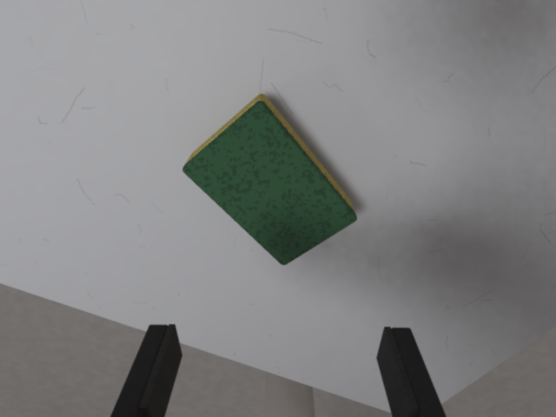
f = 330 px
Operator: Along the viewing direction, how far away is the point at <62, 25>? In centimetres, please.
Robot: 18 centimetres.
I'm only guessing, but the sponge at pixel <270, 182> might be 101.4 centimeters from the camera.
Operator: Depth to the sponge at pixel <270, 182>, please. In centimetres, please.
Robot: 20 centimetres.
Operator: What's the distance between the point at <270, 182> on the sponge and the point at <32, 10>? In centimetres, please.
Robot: 15.9 centimetres.
